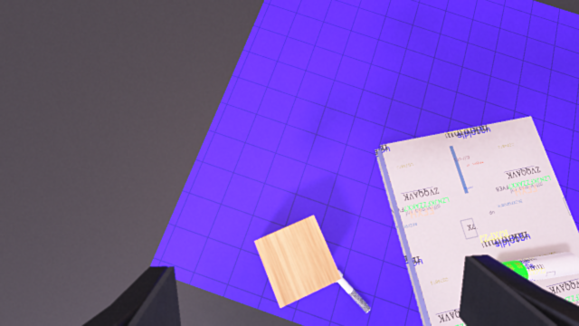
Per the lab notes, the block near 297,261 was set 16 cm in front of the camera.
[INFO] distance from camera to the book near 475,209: 20.9 cm
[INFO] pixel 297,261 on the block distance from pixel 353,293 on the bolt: 6.7 cm
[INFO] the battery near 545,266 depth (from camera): 18.9 cm
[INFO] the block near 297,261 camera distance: 16 cm
